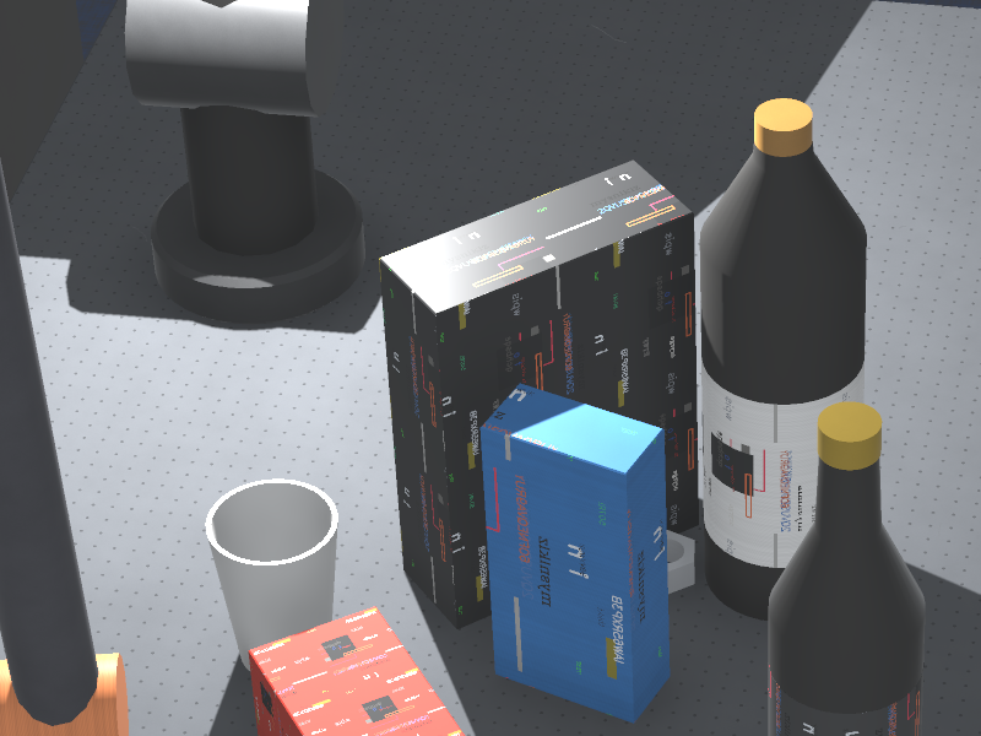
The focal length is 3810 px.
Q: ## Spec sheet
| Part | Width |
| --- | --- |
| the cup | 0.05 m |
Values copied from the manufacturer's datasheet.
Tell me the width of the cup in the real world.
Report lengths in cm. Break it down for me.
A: Real size ≈ 5.0 cm (from the question)
Answer: 5.0 cm
